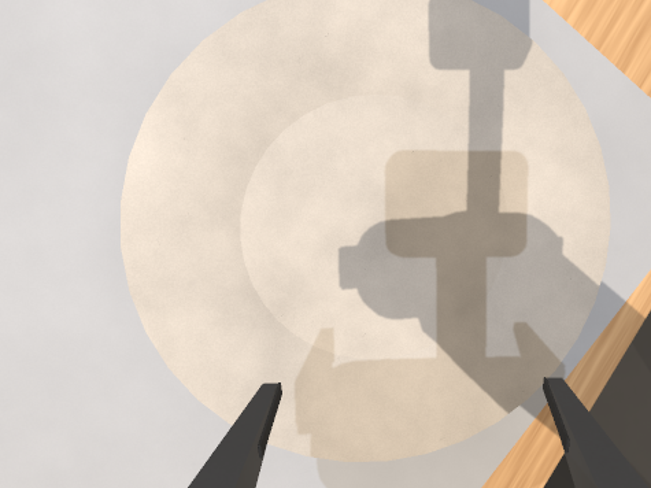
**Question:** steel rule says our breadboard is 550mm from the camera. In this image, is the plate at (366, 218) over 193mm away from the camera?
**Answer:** yep

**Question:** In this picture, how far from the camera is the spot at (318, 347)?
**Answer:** around 270mm

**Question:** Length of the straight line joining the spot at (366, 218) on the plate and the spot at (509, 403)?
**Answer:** around 117mm

